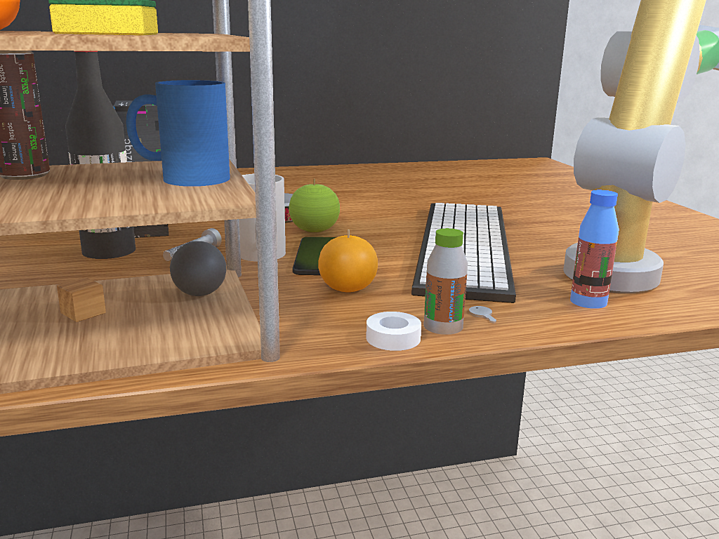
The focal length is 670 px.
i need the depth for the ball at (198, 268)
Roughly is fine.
The depth is 0.78 m.
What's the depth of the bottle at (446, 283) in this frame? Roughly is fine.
I'd say 0.73 m.
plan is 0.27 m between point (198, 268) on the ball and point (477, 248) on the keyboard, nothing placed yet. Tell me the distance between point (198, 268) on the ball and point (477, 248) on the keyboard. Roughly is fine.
roughly 0.43 m
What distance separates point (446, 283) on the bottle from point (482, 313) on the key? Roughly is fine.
About 0.09 m.
